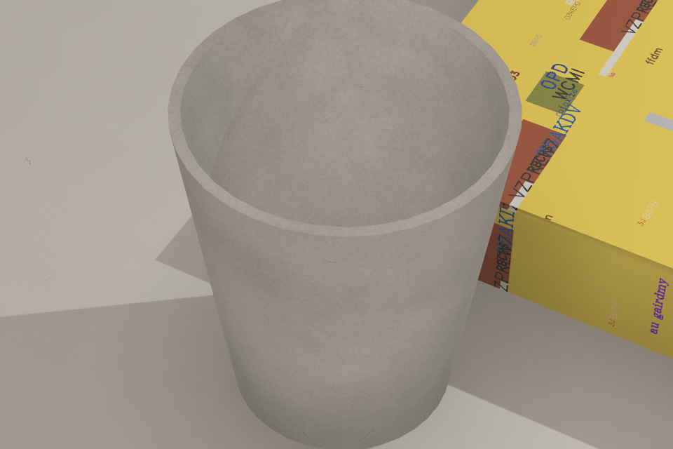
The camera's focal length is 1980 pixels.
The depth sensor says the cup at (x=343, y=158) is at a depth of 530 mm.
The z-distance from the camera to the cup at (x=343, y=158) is 530 mm.
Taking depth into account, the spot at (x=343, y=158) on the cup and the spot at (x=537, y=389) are 82 mm apart.
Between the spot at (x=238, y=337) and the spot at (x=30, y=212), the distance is 108 mm.
